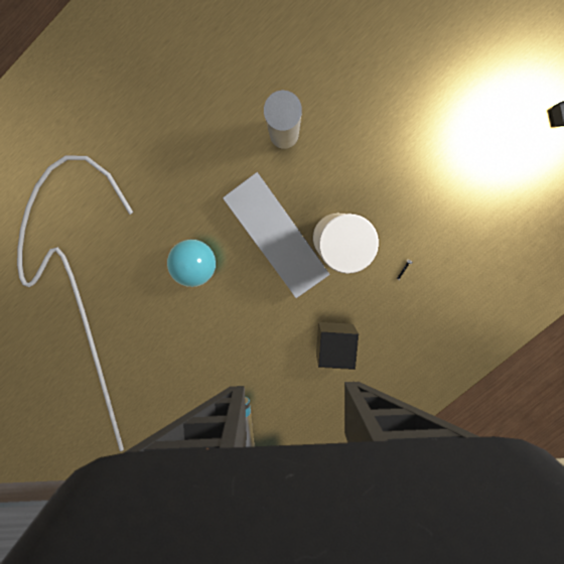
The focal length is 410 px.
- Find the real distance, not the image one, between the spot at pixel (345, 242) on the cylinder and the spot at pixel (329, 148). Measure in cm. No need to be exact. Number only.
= 11
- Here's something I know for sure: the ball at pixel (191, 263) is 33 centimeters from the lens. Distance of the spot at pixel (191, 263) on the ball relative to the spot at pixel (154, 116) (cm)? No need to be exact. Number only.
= 13
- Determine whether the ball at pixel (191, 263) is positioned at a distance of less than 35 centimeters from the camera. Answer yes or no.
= Yes
